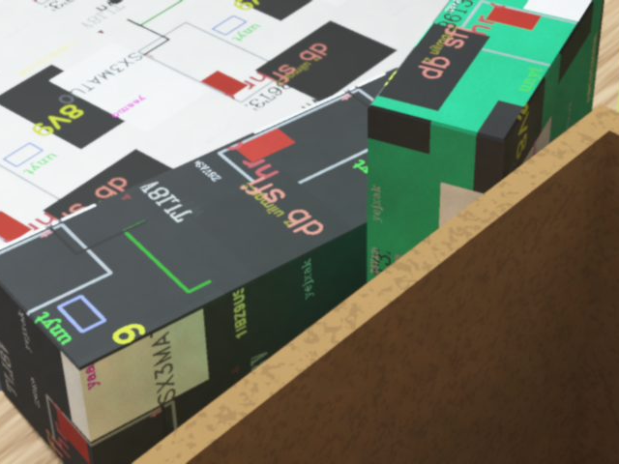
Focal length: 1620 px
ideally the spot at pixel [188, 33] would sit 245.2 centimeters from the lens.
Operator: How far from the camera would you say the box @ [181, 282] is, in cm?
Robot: 55.7
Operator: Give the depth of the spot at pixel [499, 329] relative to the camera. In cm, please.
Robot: 45.1
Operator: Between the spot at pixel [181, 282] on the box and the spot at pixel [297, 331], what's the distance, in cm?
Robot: 5.3
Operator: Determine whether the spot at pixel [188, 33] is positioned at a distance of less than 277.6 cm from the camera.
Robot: Yes.
